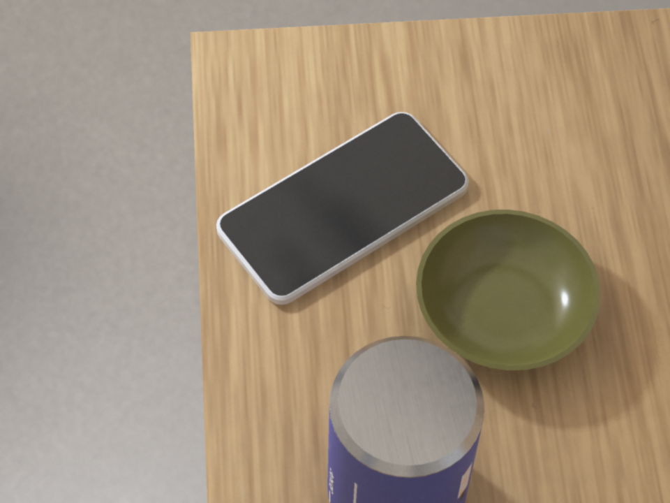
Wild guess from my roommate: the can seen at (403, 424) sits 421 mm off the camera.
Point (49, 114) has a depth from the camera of 2033 mm.
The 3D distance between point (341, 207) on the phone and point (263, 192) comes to 47 mm.
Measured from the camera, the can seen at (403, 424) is 747 mm away.
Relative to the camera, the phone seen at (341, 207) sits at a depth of 929 mm.
